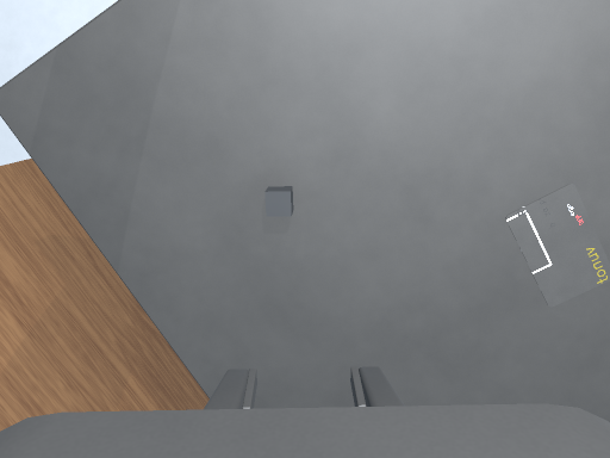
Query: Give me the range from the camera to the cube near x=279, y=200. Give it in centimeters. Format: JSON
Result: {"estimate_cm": 36.6}
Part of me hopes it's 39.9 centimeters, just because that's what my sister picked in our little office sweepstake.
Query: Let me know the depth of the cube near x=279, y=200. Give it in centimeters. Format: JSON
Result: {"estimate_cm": 36.6}
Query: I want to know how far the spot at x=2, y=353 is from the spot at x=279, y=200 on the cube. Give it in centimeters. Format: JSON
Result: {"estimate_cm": 35.7}
